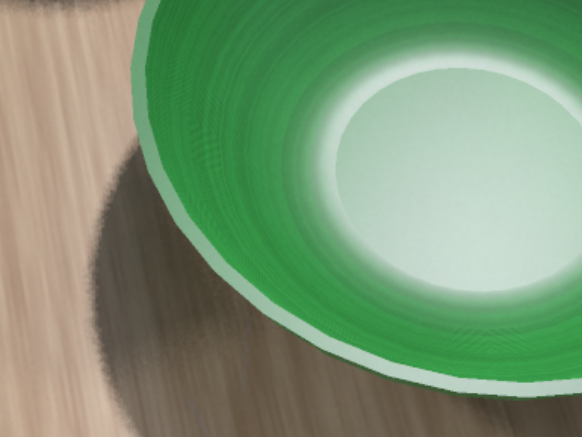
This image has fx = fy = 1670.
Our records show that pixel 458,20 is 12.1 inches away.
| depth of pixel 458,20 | 12.1 inches |
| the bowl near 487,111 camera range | 11.7 inches |
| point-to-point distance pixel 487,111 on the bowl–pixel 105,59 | 2.8 inches |
